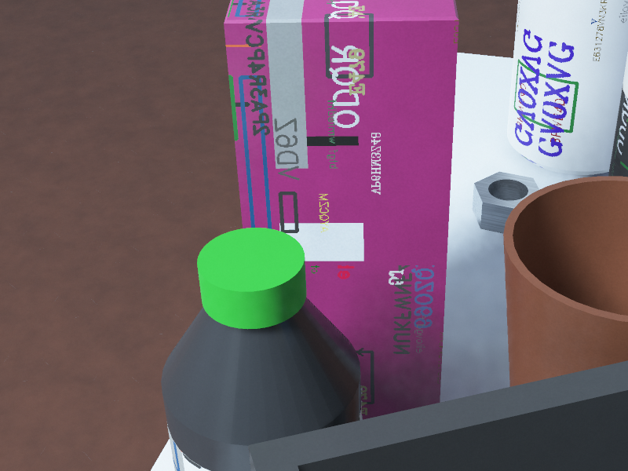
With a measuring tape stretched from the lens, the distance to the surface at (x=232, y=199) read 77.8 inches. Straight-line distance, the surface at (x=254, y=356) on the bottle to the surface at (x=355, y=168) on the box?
~3.1 inches
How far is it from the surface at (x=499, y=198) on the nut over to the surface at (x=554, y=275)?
~7.3 inches
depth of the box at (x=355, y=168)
~13.1 inches
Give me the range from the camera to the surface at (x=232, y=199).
77.8 inches
